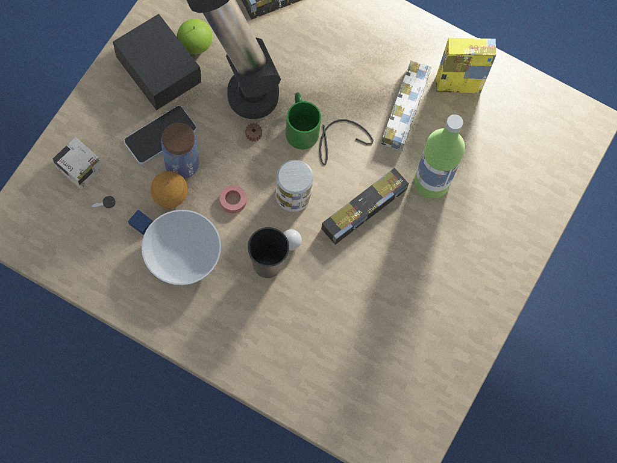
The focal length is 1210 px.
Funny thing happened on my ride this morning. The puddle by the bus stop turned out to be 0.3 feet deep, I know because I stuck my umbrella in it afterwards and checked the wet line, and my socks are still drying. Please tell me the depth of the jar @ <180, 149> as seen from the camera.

about 7.9 feet

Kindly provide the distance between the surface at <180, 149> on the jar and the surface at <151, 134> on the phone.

about 0.6 feet

